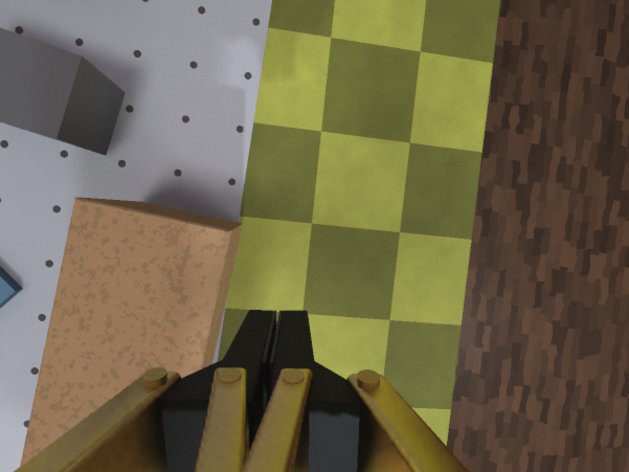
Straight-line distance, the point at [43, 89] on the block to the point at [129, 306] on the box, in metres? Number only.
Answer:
0.107
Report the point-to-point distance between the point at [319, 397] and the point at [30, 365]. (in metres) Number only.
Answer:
0.236
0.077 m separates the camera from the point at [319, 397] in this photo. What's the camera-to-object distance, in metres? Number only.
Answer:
0.077
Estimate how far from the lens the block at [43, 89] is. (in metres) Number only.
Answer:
0.173
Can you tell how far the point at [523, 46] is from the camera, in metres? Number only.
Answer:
1.217
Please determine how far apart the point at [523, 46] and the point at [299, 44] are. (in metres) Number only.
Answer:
1.269
